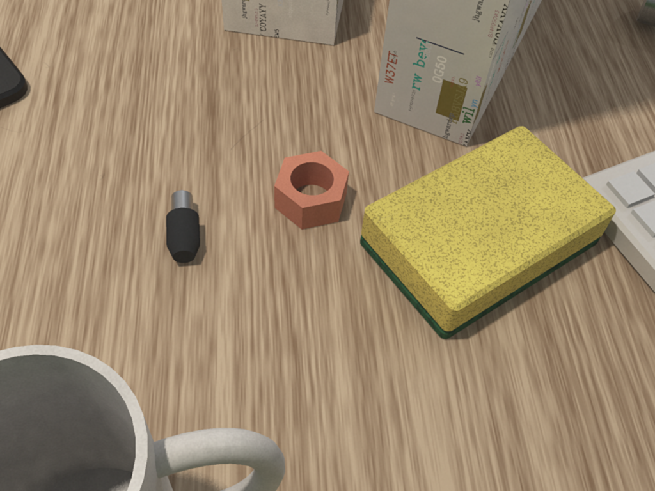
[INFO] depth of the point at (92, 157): 37.5 cm.
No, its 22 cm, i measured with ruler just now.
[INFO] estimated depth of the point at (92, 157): 22 cm.
